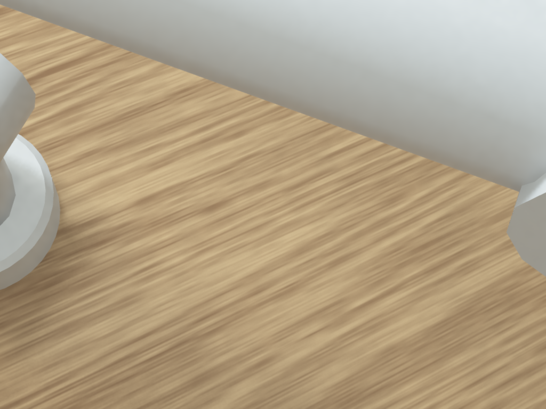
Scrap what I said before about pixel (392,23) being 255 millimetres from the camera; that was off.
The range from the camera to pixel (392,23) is 206 millimetres.
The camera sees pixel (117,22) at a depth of 212 millimetres.
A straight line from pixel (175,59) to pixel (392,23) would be 61 millimetres long.
